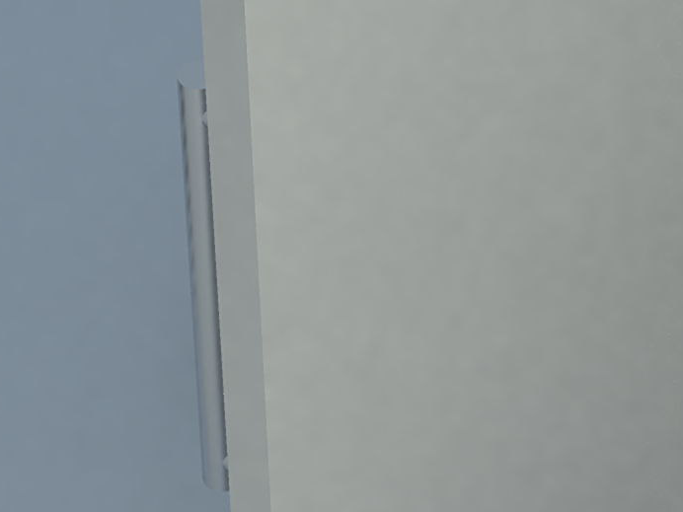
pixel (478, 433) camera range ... 1.5 meters
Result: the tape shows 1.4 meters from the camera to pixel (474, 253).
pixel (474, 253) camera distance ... 1.4 meters
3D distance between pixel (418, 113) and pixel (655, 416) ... 0.2 meters
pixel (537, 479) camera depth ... 1.5 meters
